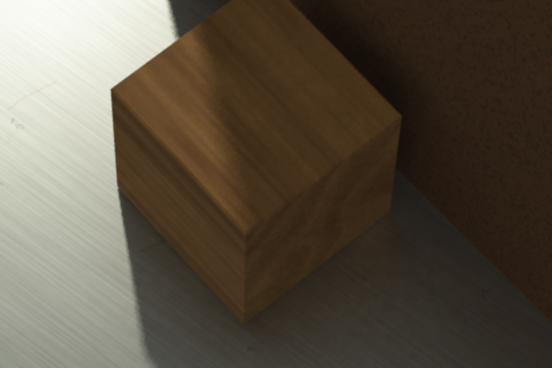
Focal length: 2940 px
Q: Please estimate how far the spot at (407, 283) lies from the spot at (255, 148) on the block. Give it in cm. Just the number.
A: 6.3
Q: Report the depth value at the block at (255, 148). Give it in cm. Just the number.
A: 63.6
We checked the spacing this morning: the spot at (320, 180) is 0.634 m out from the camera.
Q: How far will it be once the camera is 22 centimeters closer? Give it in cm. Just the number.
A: 41.4
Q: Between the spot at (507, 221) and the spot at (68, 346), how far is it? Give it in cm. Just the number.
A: 10.4
